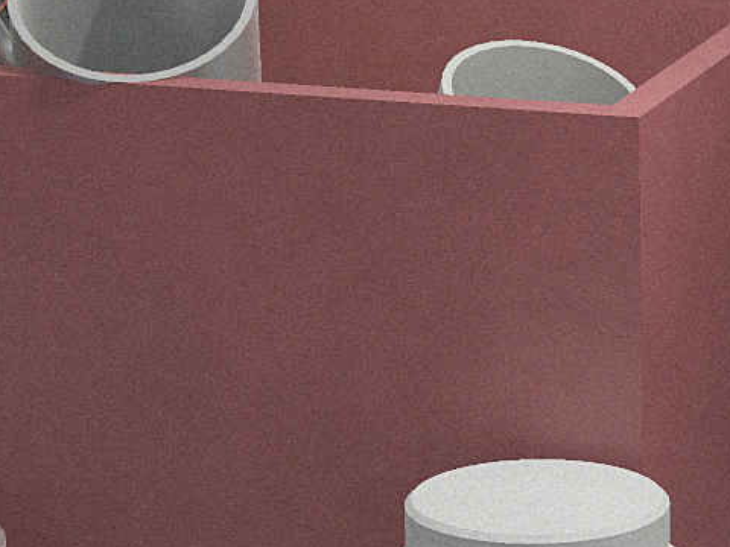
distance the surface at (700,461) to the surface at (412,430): 0.09 m
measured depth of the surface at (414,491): 1.55 m
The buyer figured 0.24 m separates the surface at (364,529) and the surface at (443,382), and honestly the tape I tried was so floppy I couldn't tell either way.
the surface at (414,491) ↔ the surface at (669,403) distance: 0.09 m
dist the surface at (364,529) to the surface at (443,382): 0.06 m
